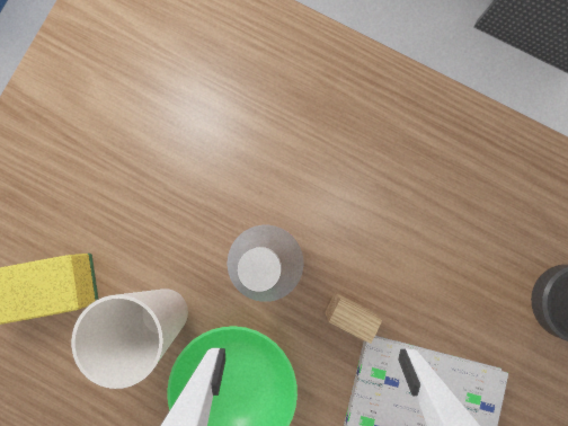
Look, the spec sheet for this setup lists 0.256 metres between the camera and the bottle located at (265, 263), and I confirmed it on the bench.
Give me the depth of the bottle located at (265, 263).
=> 0.256 metres
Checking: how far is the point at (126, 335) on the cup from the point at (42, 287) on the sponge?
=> 0.126 metres
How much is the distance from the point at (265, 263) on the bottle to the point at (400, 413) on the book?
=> 0.329 metres
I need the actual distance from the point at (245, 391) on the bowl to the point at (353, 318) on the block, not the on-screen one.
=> 0.187 metres
